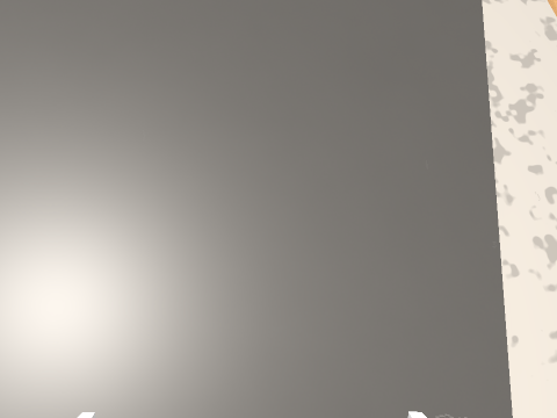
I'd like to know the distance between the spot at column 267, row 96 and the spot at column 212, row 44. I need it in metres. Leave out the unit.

0.032

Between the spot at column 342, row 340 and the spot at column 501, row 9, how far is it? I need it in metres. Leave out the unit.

0.166

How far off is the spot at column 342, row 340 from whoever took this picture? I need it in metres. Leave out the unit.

0.151

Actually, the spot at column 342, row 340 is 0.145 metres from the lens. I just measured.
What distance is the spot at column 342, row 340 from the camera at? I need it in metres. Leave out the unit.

0.145

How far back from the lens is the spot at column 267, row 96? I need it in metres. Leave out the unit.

0.172

